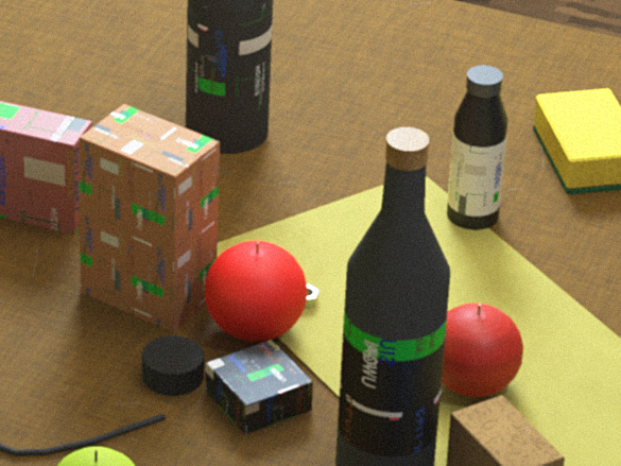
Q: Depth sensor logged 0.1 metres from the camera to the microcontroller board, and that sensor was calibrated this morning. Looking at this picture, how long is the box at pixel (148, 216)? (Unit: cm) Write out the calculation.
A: Distance ≈ 222.8 cm
Edge pixels: (145, 320), (150, 115)
Span in the image = √((150 − 145)² + (320 − 115)²) = 205 px
Focal length ≈ 2720 px
Physical span = distance × span in the image / focal length = 222.8 × 205 / 2720 = 16.8 cm
